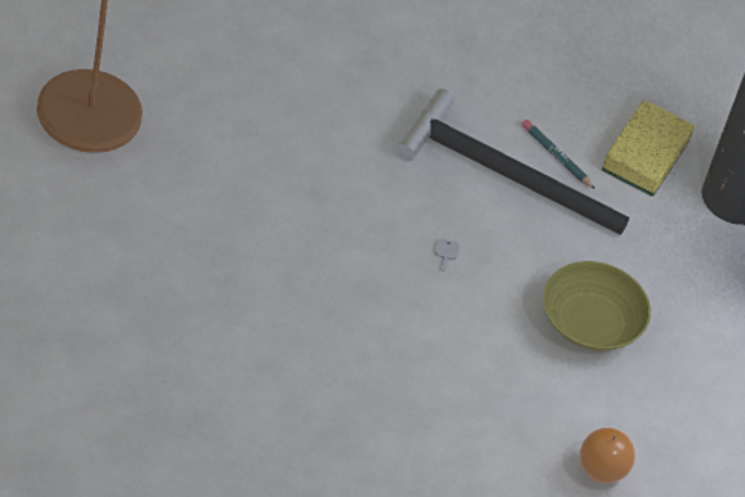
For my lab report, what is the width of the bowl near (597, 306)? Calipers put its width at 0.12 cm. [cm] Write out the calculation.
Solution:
0.12 cm can't be right, so I'll go by the picture.
Distance ~ 437.3 cm
Opposite edges: (544, 306), (649, 306)
Size in pixels = 649 - 544 = 105 px
Focal length ~ 3680 px
True size = distance * size in pixels / focal length = 437.3 * 105 / 3680 = 12.5 cm
